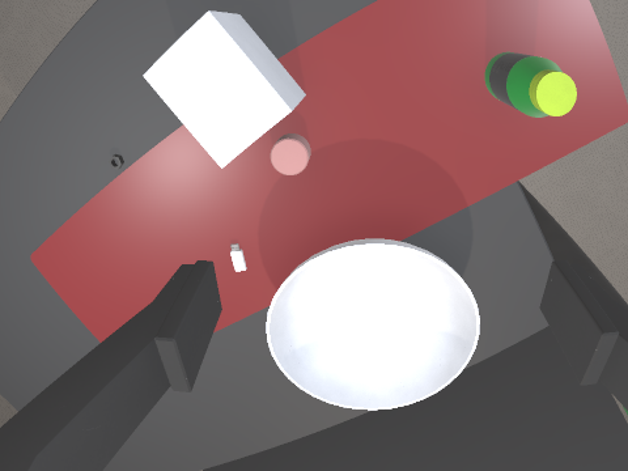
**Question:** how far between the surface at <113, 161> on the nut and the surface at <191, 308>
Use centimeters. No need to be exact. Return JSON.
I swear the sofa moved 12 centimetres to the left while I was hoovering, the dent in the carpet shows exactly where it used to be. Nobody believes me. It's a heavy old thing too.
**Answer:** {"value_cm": 35}

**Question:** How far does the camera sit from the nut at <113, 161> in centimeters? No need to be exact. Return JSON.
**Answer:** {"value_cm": 40}

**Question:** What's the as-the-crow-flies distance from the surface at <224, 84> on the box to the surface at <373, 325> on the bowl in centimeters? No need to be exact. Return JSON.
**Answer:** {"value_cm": 29}

